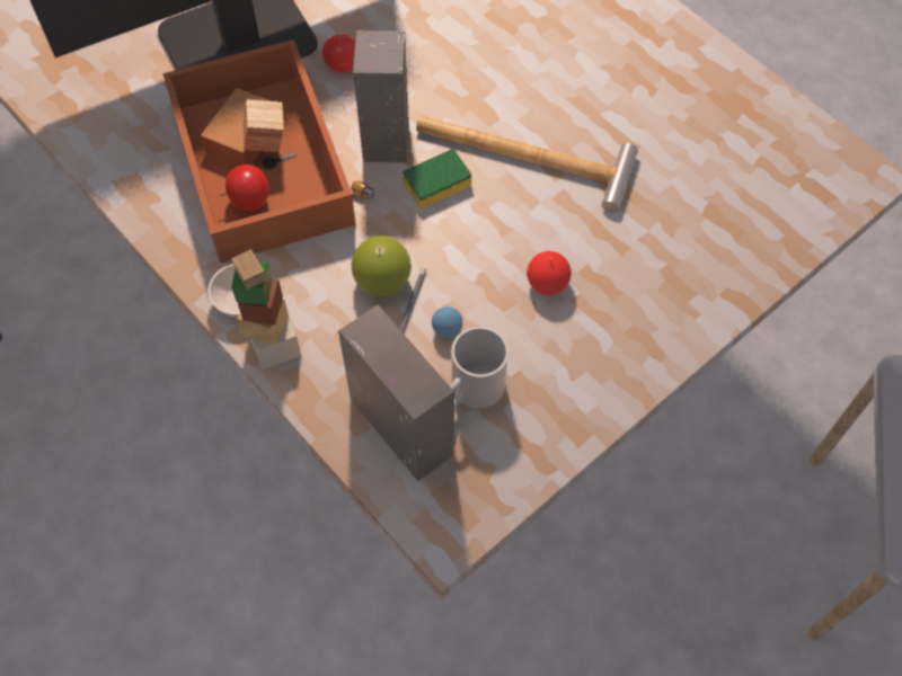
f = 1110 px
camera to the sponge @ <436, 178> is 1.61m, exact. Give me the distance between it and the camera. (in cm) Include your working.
Distance from the camera = 161.0 cm (given)
There's nothing to calculate: the depth is 161.0 cm.
